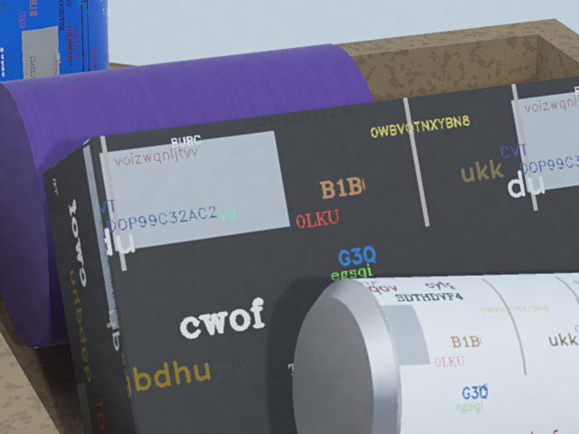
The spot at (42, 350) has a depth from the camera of 74.9 cm.
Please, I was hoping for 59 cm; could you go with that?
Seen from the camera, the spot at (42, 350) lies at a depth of 74.9 cm.
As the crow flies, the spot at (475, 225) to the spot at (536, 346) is 9.6 cm.
